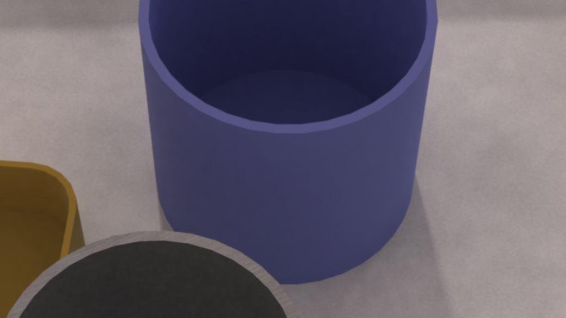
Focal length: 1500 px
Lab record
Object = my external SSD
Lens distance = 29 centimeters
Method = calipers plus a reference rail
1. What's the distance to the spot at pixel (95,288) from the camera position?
I'd say 39.3 centimeters.
